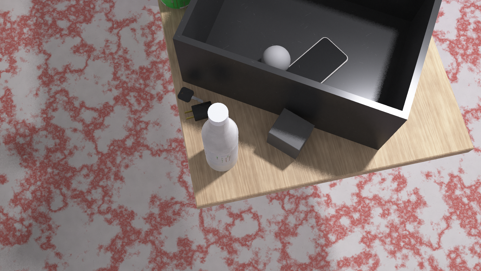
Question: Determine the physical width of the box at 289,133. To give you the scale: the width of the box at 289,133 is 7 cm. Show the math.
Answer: True span = 7.0 cm (your figure)
Answer: 7.0 cm
